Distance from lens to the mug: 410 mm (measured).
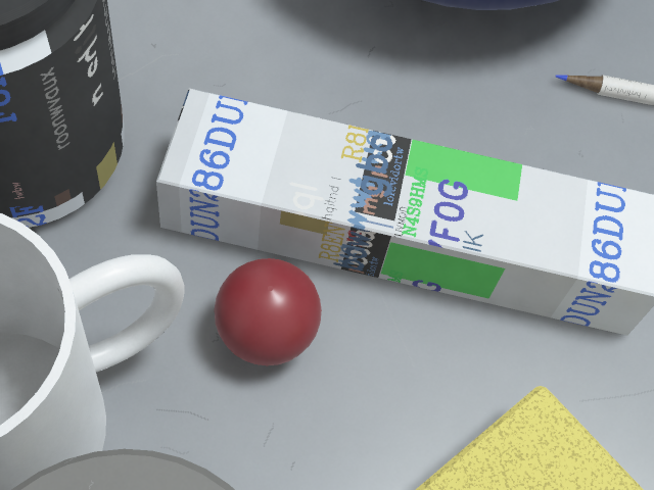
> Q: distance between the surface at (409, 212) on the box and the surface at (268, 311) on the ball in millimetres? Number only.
73
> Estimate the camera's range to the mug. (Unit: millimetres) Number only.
410
